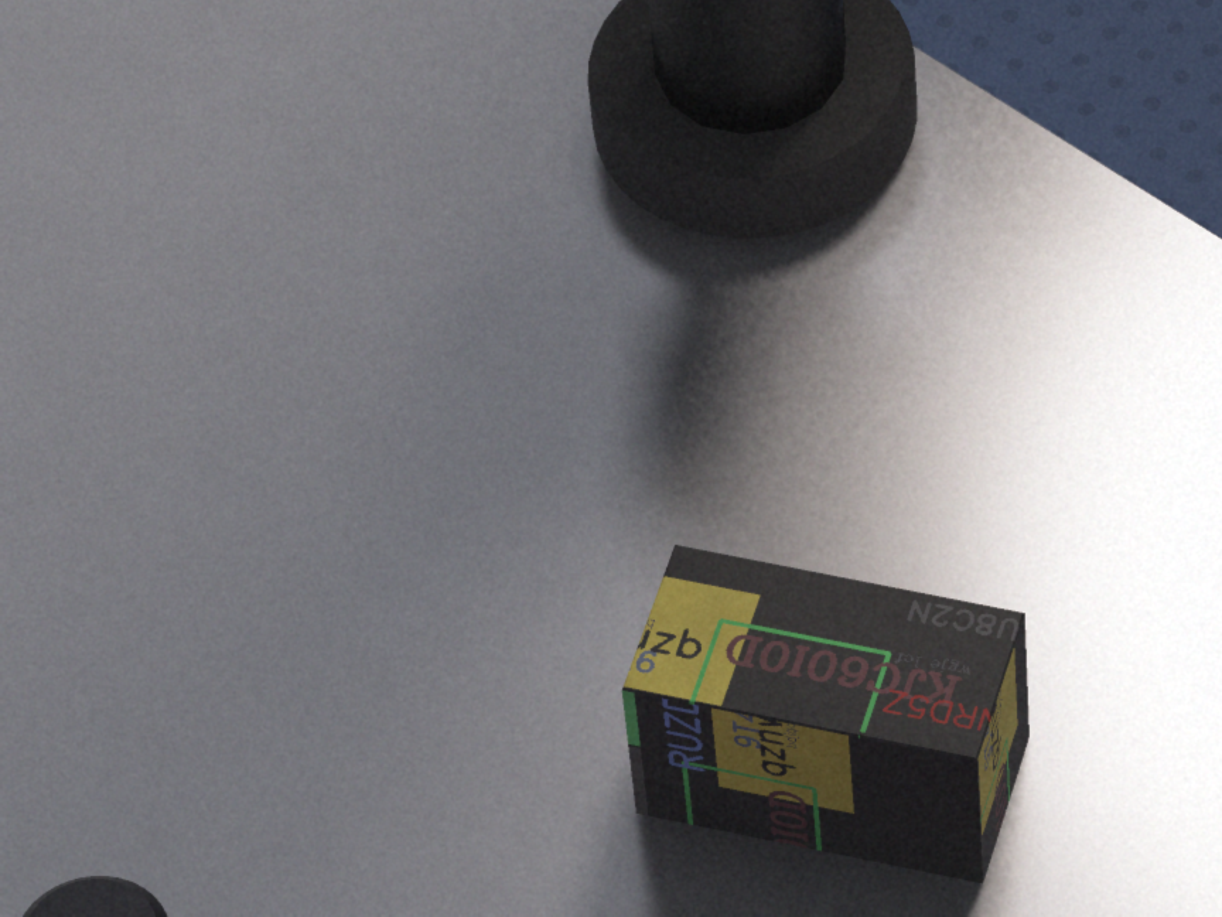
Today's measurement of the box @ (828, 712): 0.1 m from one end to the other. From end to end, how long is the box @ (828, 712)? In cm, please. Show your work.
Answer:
True span = 10.0 cm (given)
There's nothing to calculate: the length is 10.0 cm.
